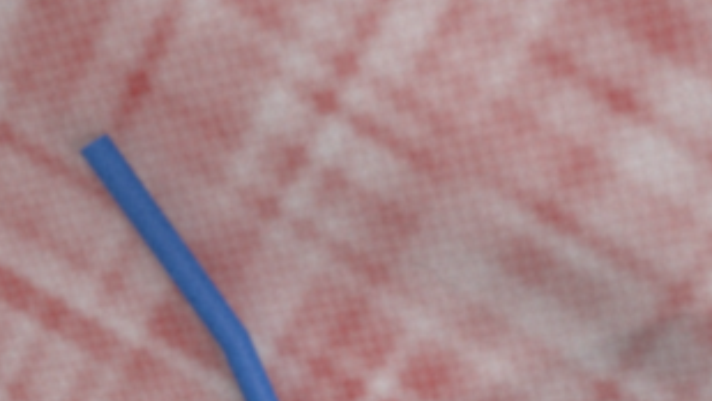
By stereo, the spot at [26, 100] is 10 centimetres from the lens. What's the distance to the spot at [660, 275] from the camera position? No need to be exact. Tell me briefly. 9 centimetres.
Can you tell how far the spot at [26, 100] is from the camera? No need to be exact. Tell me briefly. Depth: 10 centimetres.
